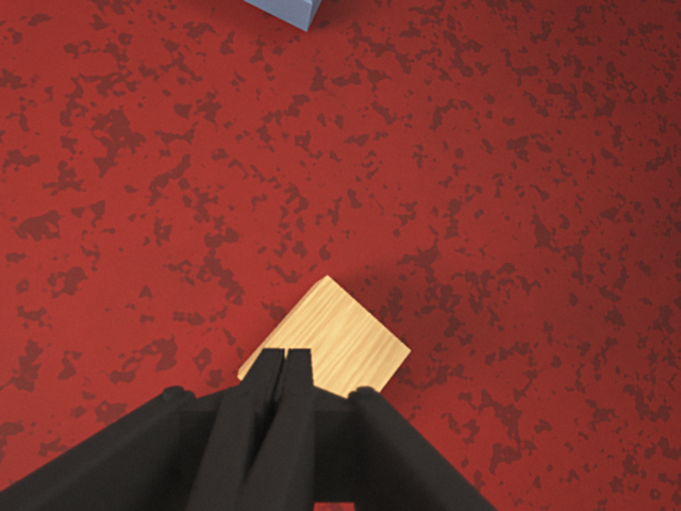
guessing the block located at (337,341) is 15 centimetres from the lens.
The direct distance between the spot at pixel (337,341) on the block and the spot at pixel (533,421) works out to 12.2 centimetres.
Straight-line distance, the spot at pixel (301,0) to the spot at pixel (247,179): 9.1 centimetres.
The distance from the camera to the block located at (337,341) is 17.7 centimetres.
